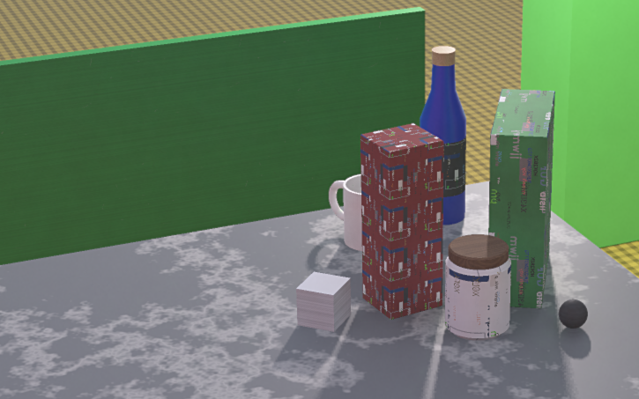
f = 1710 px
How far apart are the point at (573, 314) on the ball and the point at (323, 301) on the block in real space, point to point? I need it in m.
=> They're about 0.29 m apart.
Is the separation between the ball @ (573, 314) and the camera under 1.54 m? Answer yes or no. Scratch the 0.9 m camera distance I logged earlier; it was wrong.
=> no
